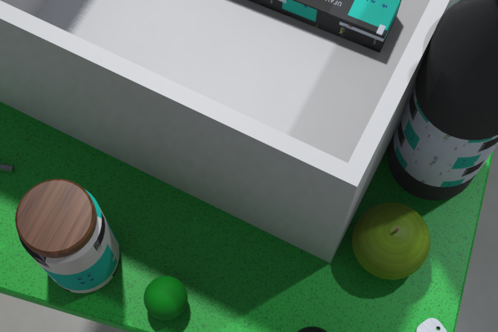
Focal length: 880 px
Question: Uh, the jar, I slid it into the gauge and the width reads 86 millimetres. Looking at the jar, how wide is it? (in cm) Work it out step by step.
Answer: Real size = 8.6 cm (from the question)
There's nothing to calculate: the width is 8.6 cm.
